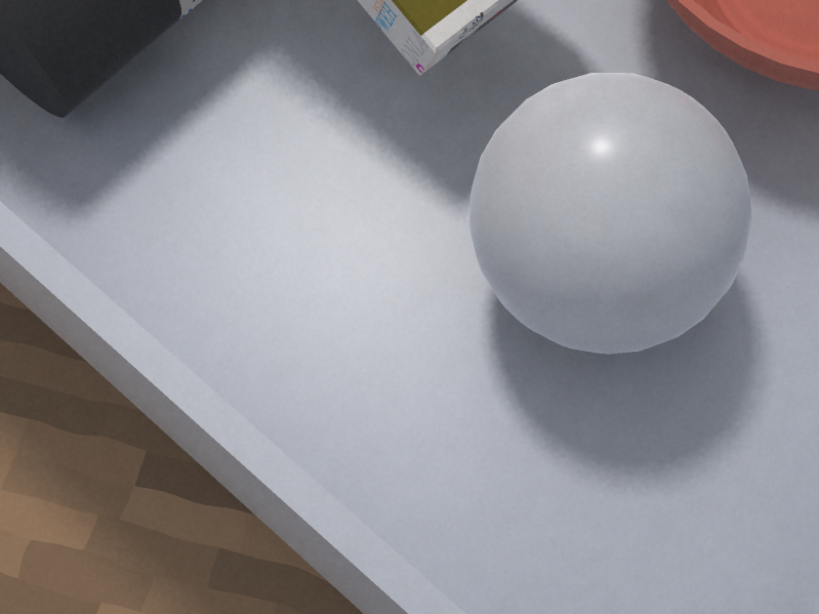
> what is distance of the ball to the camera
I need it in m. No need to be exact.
~0.29m
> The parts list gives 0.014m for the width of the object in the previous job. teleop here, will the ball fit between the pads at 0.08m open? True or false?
true
